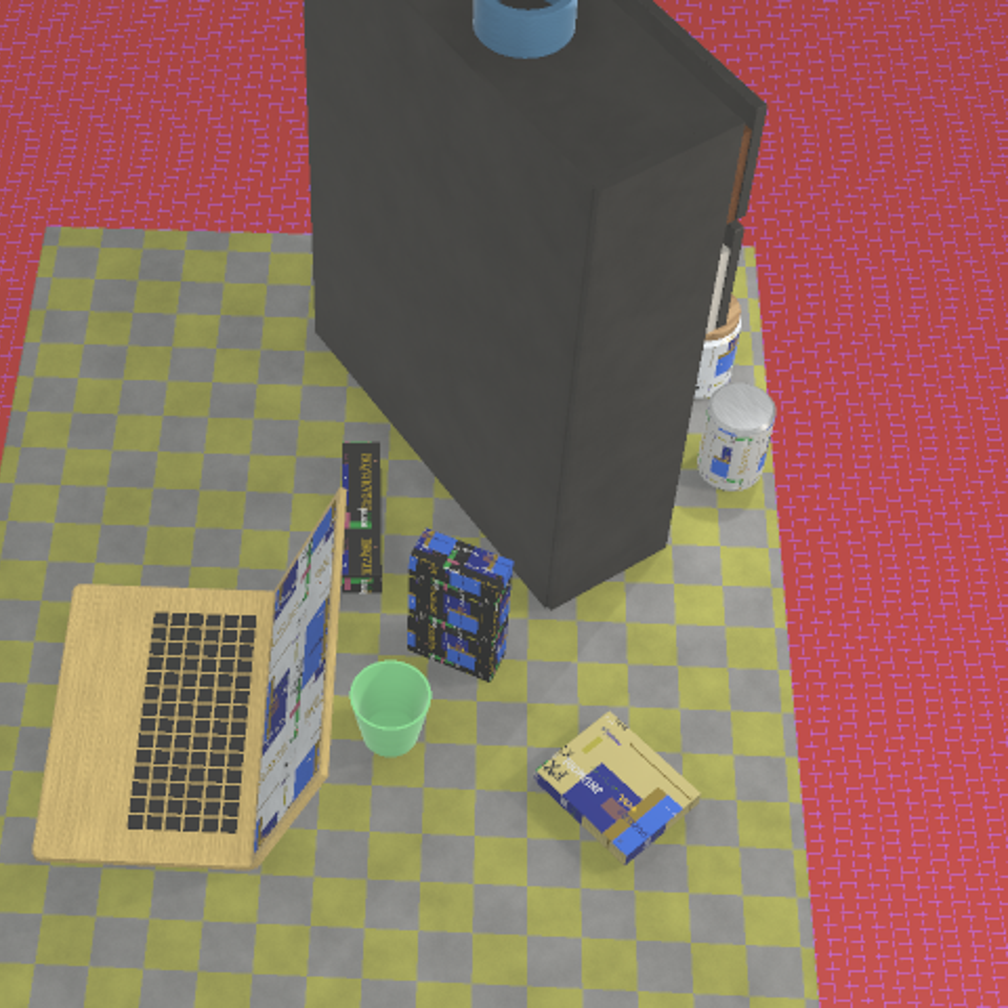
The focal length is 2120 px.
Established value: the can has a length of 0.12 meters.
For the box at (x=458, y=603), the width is 0.11 meters.
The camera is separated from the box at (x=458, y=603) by 2.11 meters.
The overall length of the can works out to 0.12 meters.
